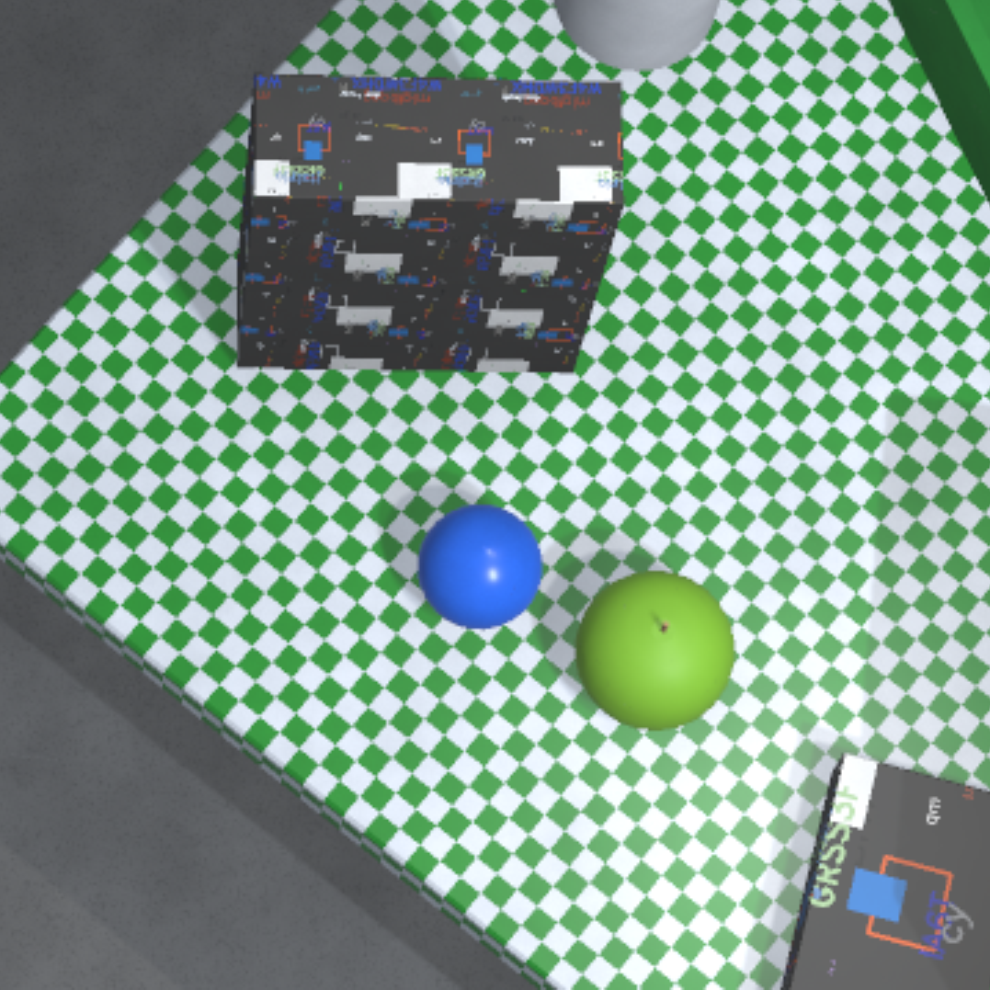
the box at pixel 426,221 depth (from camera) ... 1.98 m
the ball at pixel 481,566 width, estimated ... 0.06 m
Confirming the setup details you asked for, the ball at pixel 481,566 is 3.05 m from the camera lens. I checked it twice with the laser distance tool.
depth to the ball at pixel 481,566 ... 3.05 m
